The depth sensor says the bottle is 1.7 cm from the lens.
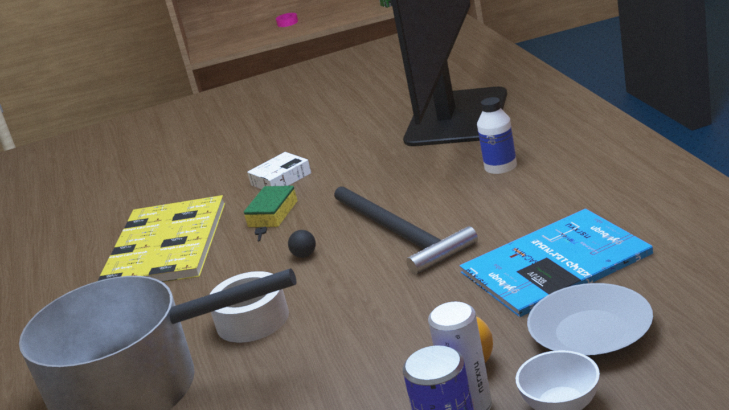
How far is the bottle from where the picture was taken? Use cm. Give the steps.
1.7 cm can't be right, so I'll go by the picture.
Actual size ≈ 5.2 cm
Endpoints: (480, 138), (512, 132)
Size in the image = √((512 − 480)² + (138 − 132)²) = 33 px
Focal length ≈ 1060 px
Depth = focal length × actual size / size in the image = 1060 × 5.2 / 33 = 167.0 cm
